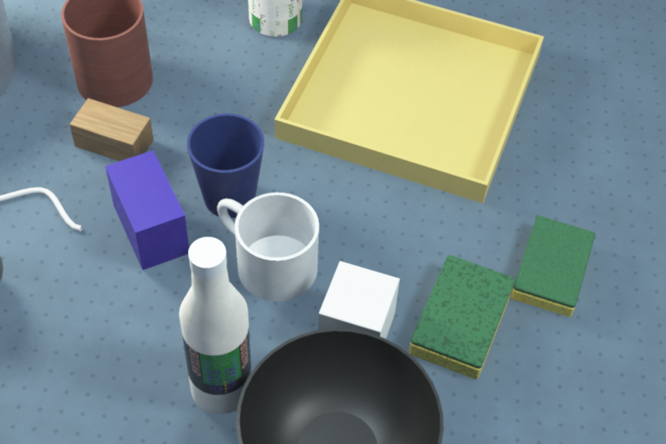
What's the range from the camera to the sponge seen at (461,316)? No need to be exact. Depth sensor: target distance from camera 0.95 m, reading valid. 0.95 m
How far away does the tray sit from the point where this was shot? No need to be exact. 1.13 m
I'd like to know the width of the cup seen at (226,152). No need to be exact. 0.07 m
